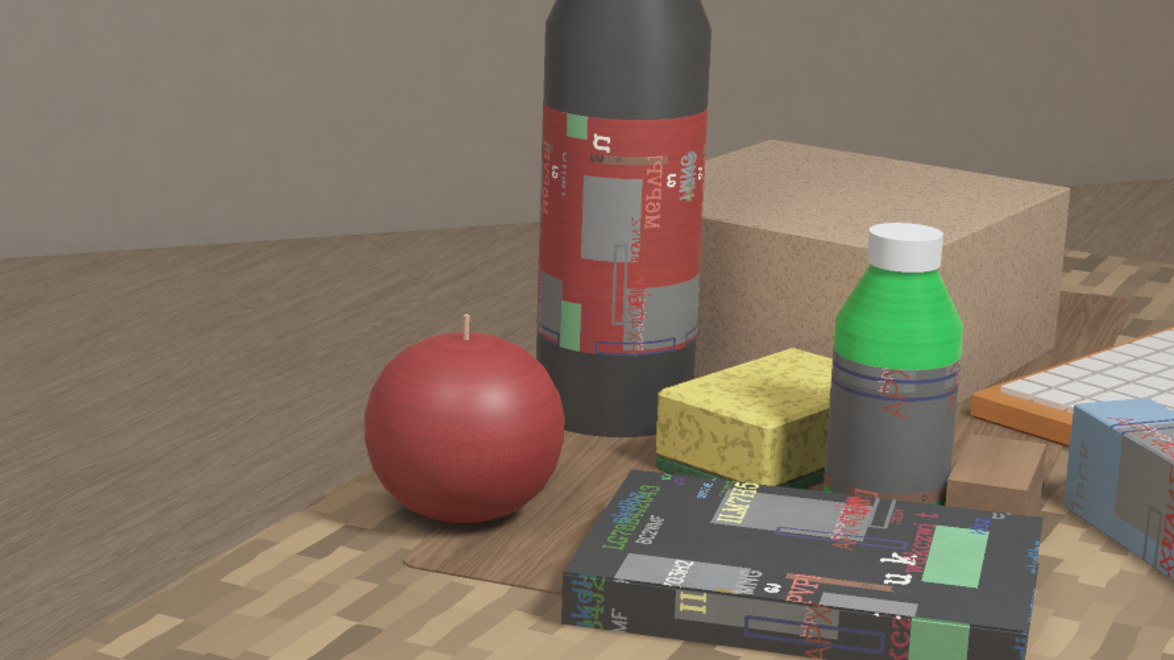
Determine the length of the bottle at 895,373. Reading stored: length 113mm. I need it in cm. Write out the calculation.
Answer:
True span: about 11.3 cm, as given
There's nothing to calculate: the length is 11.3 cm.
